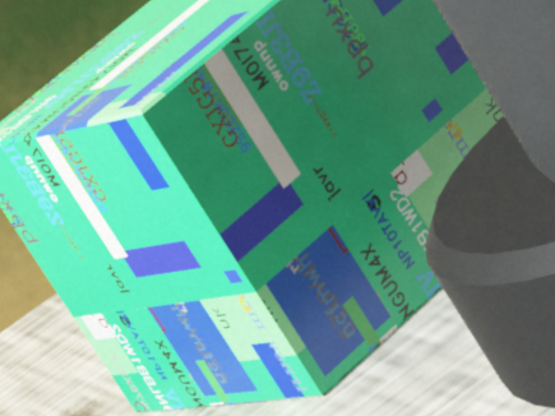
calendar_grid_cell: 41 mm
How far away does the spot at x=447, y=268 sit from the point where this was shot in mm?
669 mm
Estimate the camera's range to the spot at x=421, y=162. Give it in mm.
771 mm
